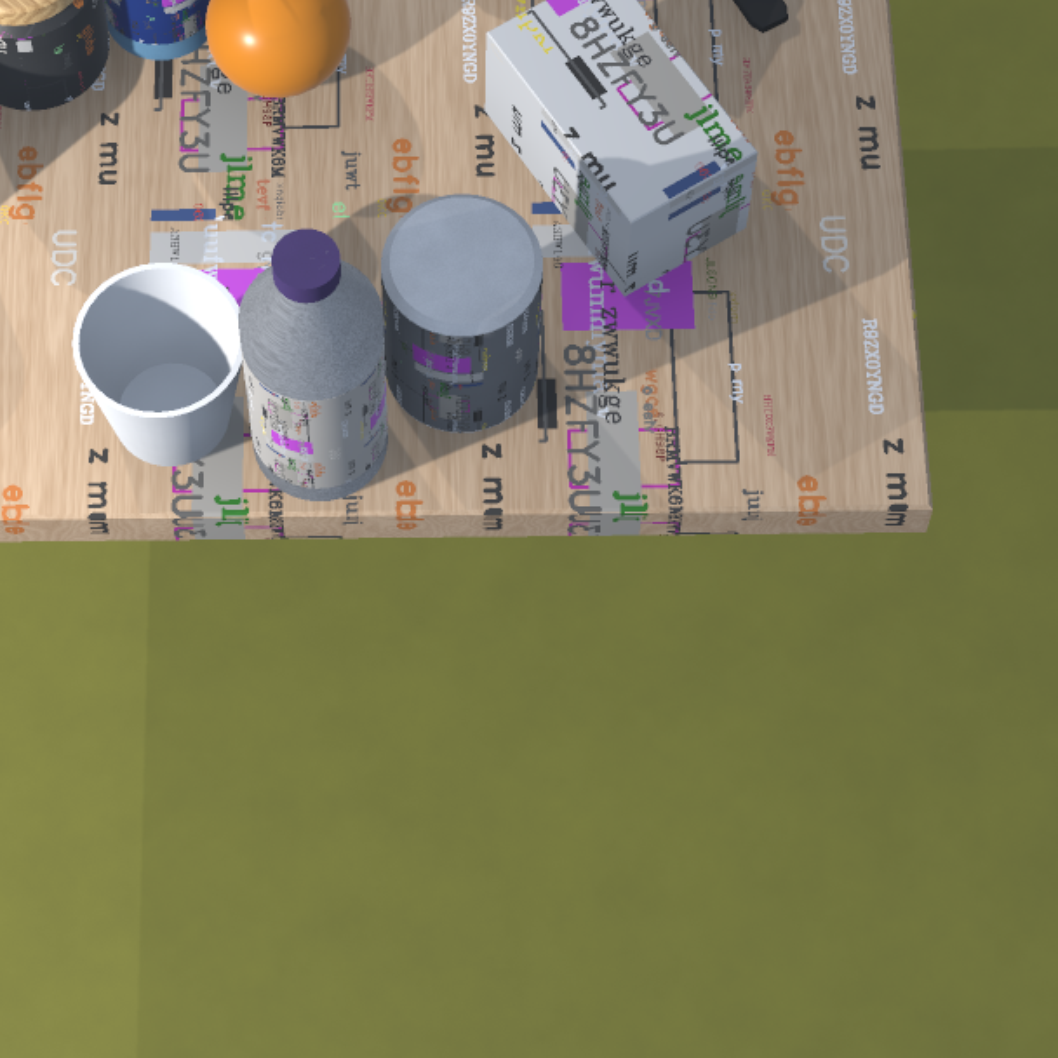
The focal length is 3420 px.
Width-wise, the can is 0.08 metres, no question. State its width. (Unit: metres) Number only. 0.08
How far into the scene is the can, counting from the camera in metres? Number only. 1.74
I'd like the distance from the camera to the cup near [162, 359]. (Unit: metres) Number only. 1.88
